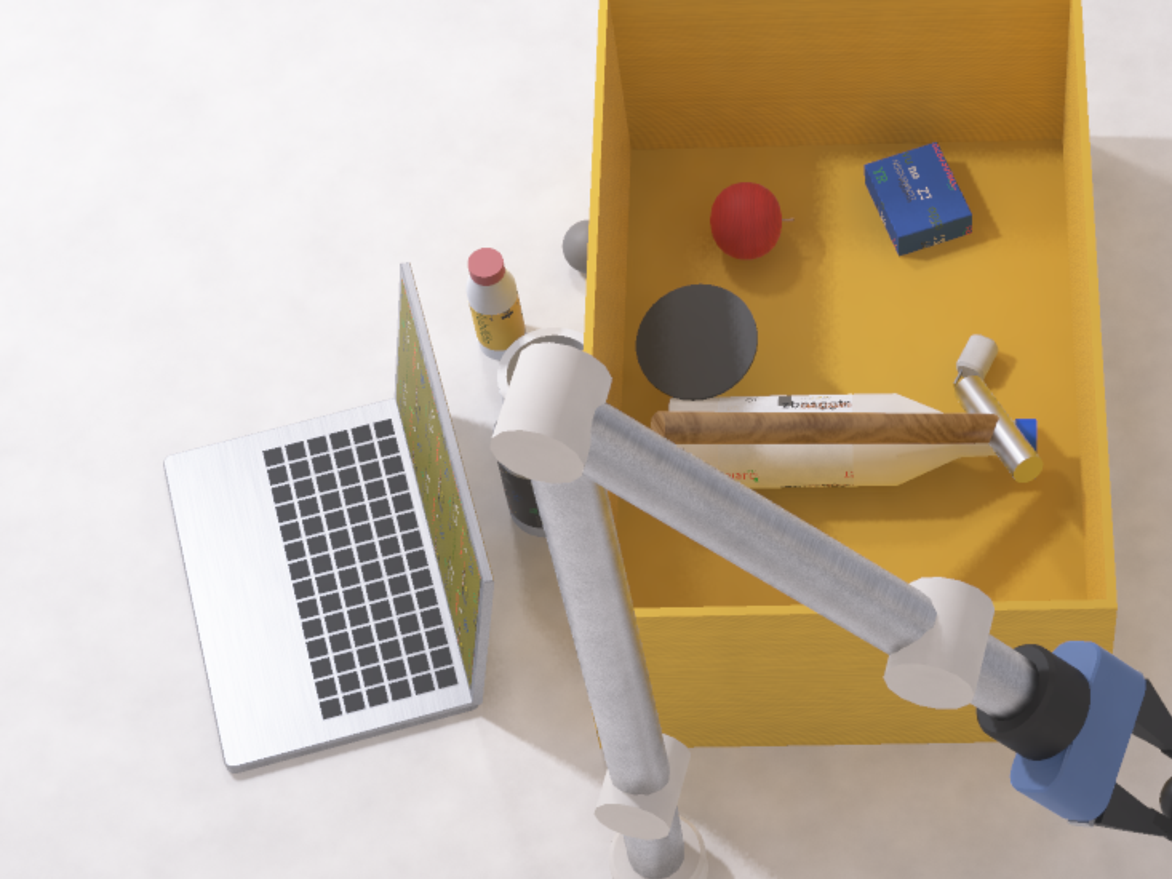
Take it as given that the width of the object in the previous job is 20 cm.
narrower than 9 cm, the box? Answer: yes
